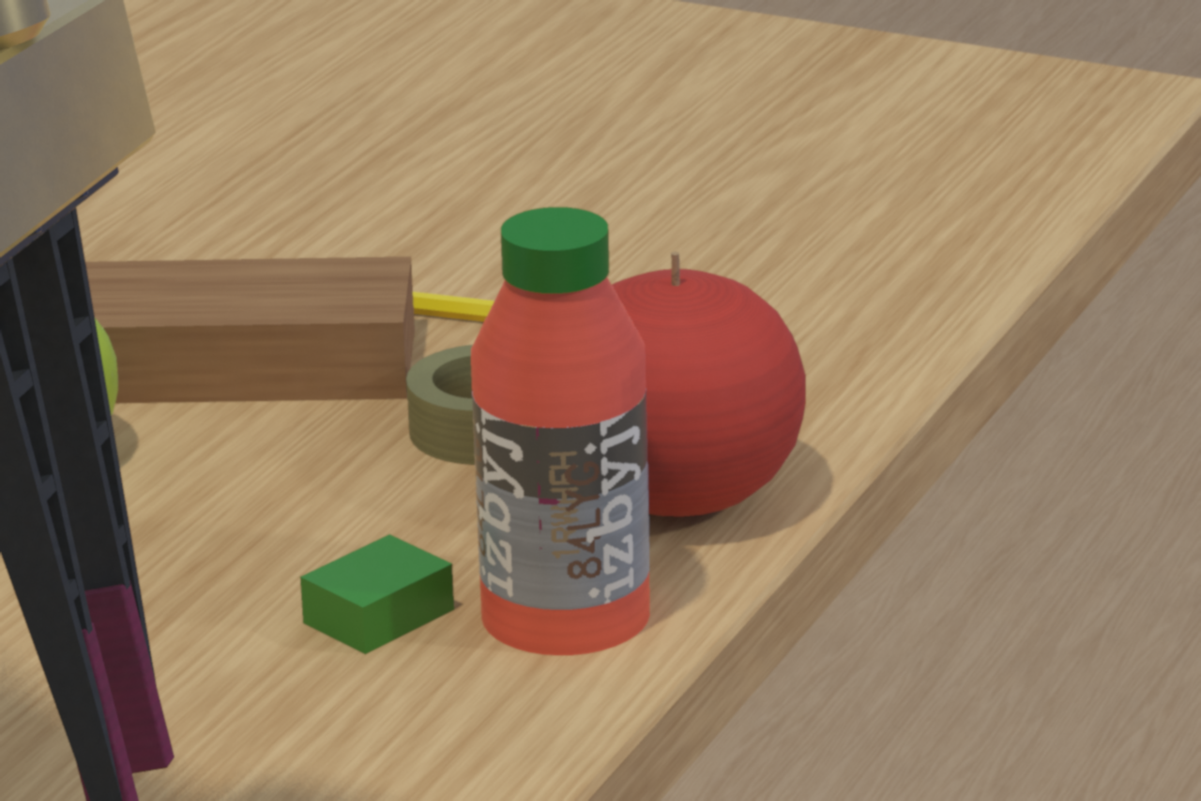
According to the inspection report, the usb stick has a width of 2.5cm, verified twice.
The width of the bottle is 5cm.
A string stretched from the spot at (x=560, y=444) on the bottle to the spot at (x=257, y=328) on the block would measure 20cm.
